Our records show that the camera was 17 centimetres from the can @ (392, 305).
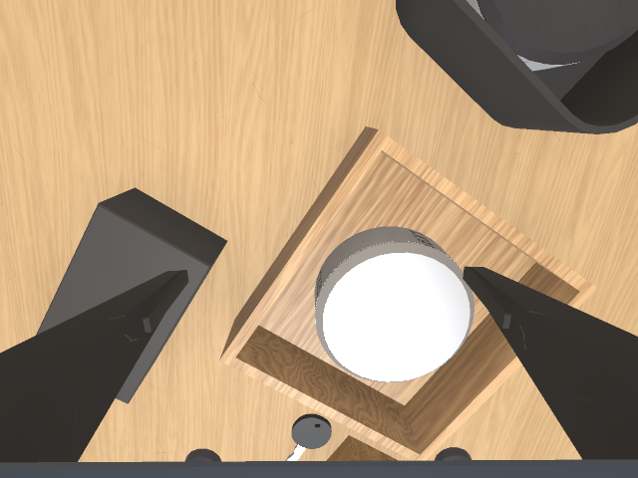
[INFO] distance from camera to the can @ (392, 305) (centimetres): 17
